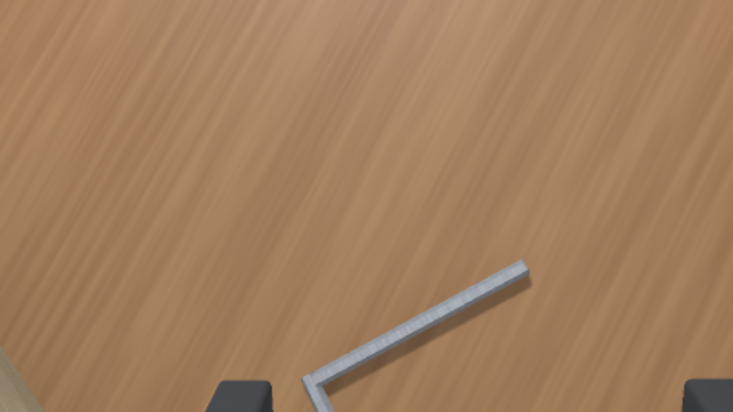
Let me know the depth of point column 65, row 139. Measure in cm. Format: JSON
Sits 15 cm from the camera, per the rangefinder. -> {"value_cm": 15}
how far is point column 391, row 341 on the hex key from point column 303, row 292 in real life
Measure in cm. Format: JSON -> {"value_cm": 2}
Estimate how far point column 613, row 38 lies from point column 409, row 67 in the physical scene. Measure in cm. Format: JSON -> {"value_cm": 4}
